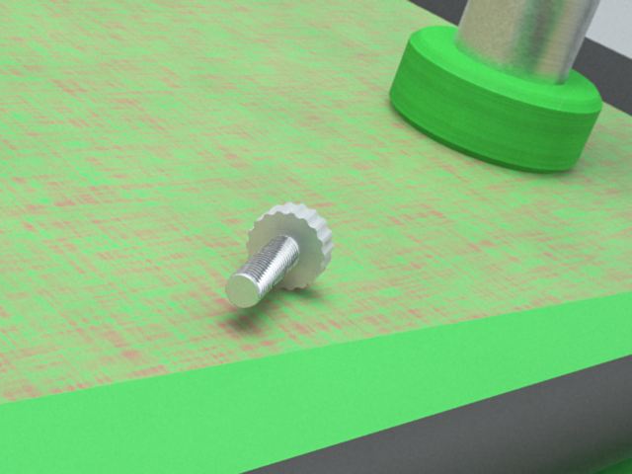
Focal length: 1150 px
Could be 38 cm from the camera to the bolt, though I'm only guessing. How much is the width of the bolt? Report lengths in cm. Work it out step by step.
Distance from the camera ≈ 33.2 cm
Endpoints: (249, 231), (304, 287)
Size in pixels = √((304 − 249)² + (287 − 231)²) = 78 px
Physical size = distance from the camera × size in pixels ÷ focal length = 33.2 × 78 ÷ 1150 = 2.3 cm
